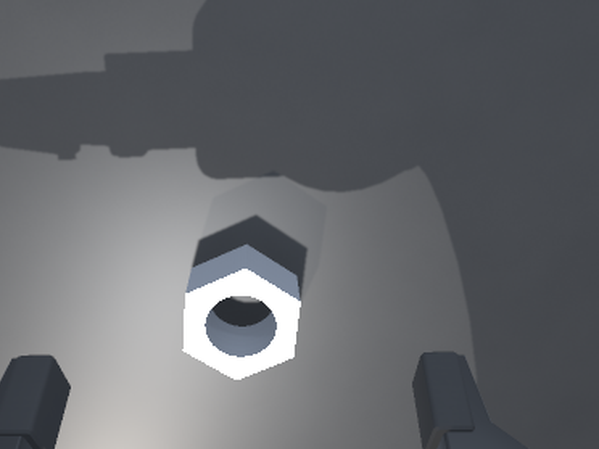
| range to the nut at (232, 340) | 17.8 centimetres. |
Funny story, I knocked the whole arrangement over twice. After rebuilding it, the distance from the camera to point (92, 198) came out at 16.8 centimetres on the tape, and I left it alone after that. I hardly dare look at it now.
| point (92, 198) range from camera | 16.8 centimetres. |
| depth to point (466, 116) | 16.7 centimetres. |
